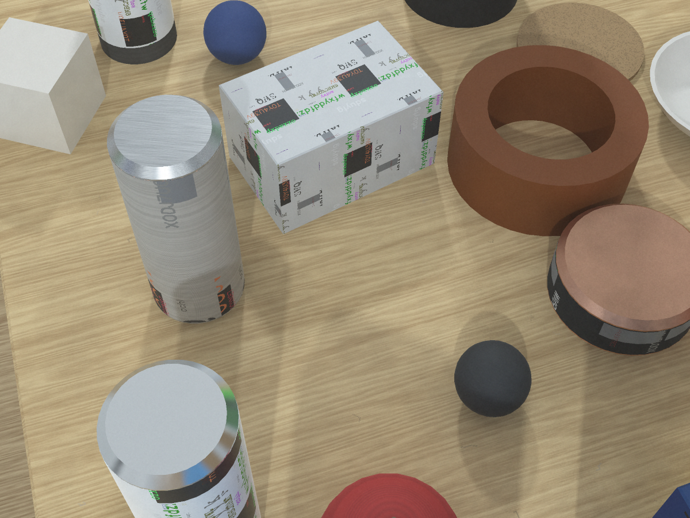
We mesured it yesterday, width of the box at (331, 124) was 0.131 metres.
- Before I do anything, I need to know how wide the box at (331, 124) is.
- 0.131 metres
